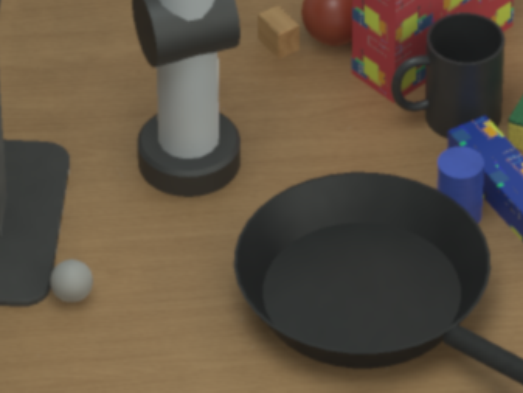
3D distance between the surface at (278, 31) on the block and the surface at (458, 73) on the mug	0.2 m
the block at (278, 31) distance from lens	4.3 m
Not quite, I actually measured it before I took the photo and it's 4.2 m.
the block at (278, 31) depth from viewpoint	4.2 m
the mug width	0.1 m
